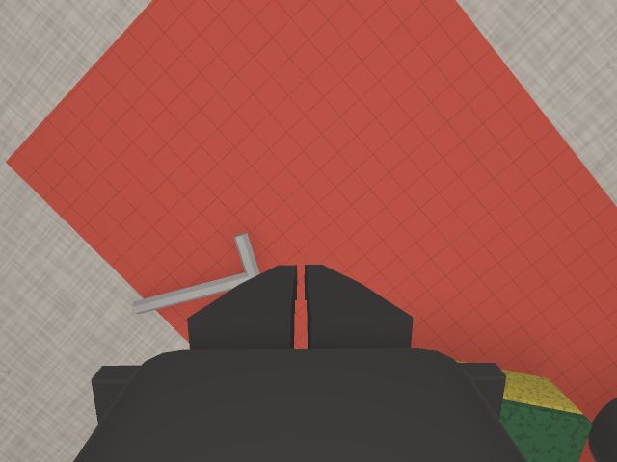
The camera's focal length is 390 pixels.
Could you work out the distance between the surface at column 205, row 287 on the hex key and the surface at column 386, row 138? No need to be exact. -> My estimate is 0.13 m.
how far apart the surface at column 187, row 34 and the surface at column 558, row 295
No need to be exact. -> My estimate is 0.24 m.
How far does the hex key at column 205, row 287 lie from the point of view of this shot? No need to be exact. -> That's 0.22 m.
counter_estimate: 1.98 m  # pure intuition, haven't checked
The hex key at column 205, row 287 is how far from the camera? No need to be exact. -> 0.22 m, roughly.
